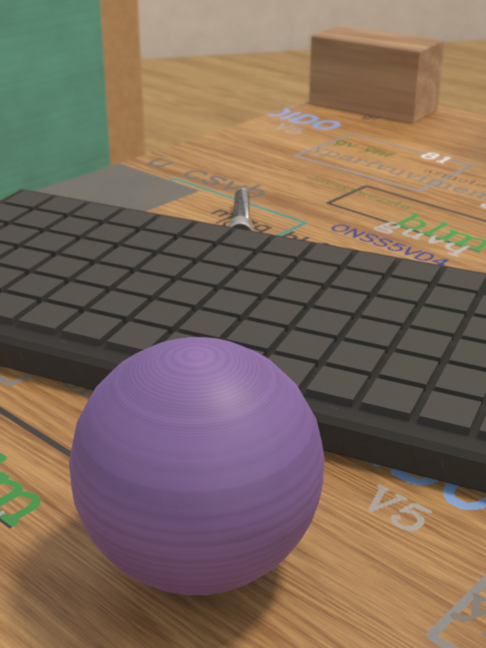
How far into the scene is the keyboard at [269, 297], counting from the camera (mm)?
Approximately 386 millimetres.
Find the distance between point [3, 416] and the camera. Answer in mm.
Approximately 342 millimetres.
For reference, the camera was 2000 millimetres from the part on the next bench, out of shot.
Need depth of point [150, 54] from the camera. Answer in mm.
Approximately 3593 millimetres.
